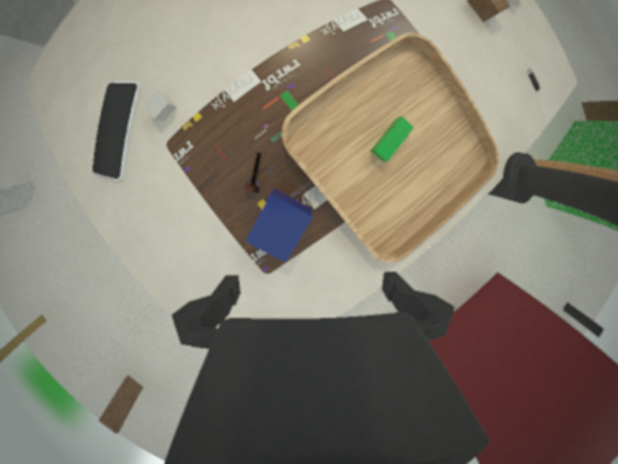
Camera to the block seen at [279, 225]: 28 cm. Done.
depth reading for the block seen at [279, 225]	28 cm
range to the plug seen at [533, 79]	26.3 cm
